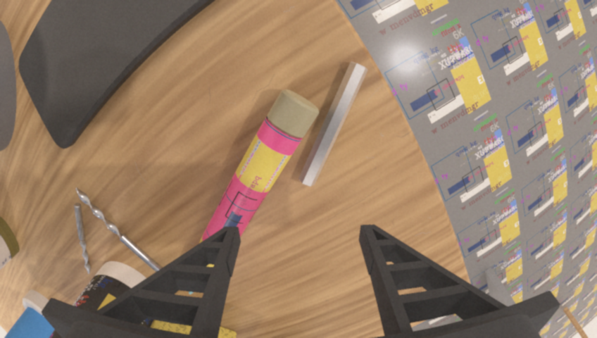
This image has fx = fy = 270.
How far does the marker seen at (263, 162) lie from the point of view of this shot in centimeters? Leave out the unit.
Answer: 10.3
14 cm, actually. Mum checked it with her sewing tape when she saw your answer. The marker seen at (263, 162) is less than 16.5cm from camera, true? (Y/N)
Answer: Y
